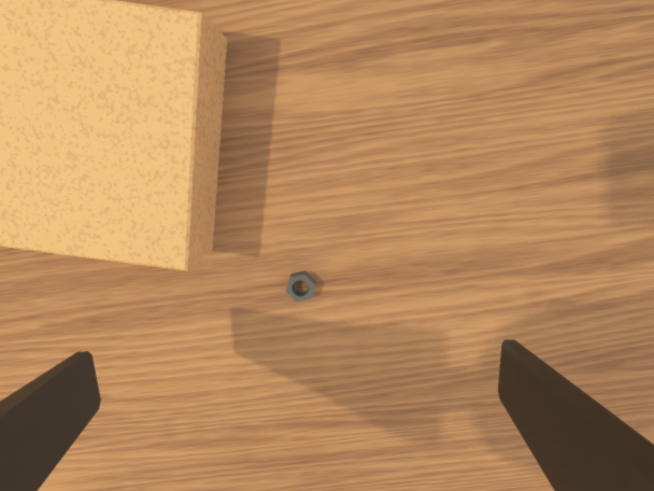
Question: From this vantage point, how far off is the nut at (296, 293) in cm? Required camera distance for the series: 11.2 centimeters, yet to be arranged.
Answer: Around 15.2 cm.

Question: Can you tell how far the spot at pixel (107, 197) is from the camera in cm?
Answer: Around 11.8 cm.

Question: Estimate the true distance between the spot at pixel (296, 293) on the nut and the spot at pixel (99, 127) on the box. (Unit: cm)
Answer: Around 8.1 cm.

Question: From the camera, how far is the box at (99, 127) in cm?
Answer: Around 11.4 cm.

